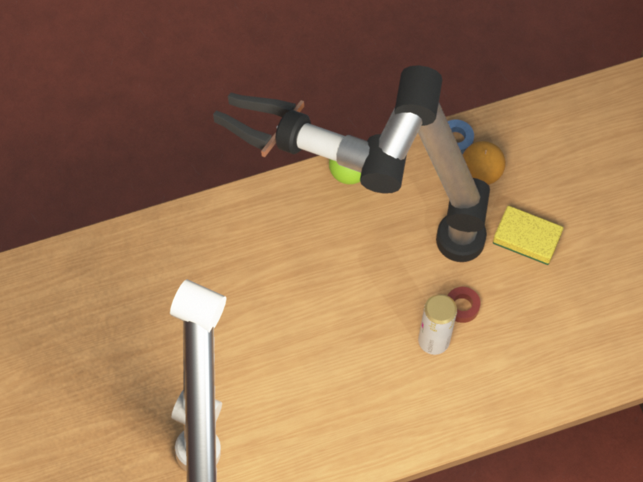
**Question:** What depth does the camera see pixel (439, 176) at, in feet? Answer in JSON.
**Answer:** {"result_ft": 11.8}

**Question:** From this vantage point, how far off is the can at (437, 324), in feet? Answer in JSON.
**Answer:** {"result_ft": 11.8}

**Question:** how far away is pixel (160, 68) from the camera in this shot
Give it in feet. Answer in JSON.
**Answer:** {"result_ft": 16.2}

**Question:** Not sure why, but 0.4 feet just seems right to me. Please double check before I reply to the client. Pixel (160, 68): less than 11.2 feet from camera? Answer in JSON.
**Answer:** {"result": false}

